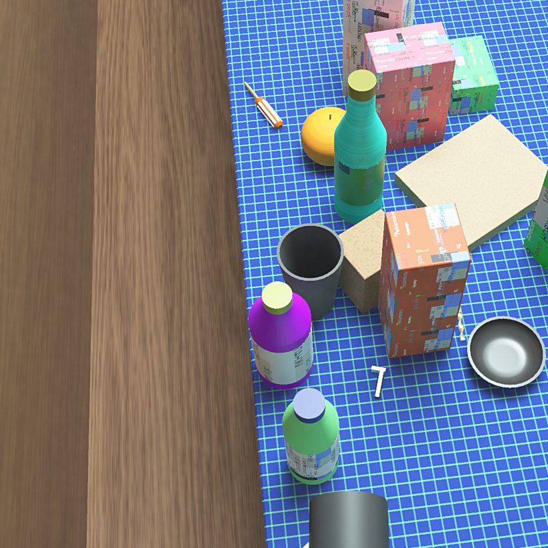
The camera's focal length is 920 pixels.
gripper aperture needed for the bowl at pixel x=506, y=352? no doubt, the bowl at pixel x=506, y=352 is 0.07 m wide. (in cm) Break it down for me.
Physical size = 7.0 cm (from the question)
No estimate is needed, so the answer is 7.0 cm.
